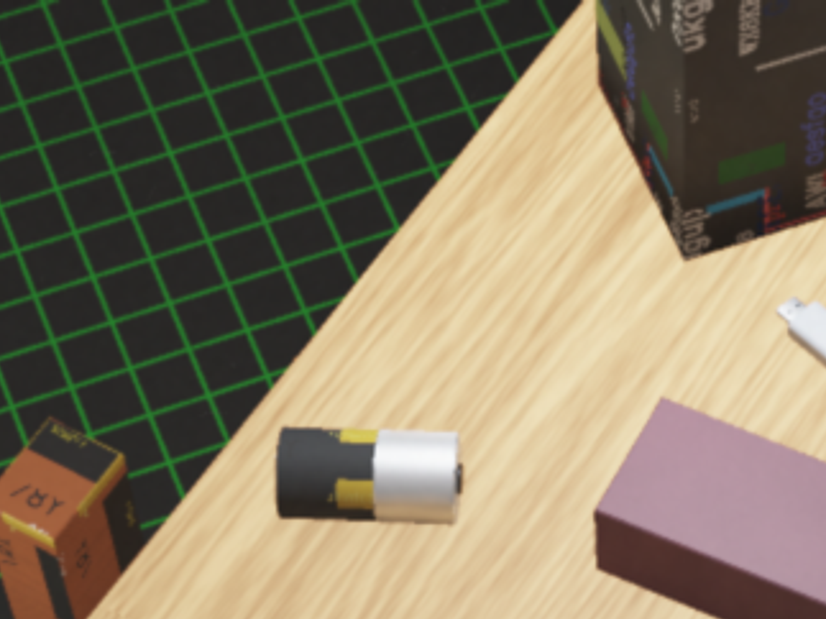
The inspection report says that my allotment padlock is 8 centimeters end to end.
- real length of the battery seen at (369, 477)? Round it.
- approximately 5 centimeters
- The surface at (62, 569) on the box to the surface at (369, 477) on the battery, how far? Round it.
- approximately 43 centimeters
